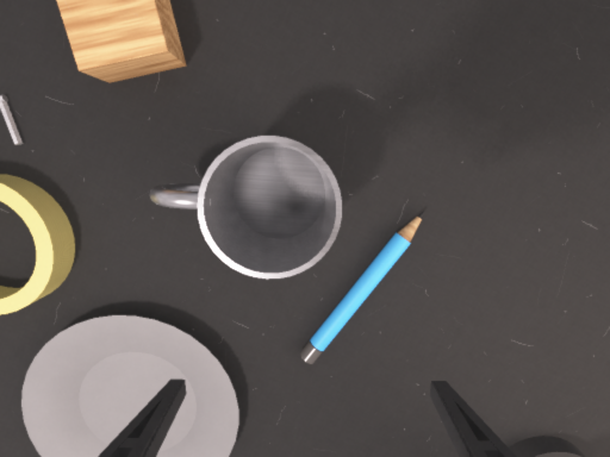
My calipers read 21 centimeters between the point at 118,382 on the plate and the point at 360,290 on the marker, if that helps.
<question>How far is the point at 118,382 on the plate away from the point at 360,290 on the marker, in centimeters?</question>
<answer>21</answer>
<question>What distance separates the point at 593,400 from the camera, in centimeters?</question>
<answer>30</answer>
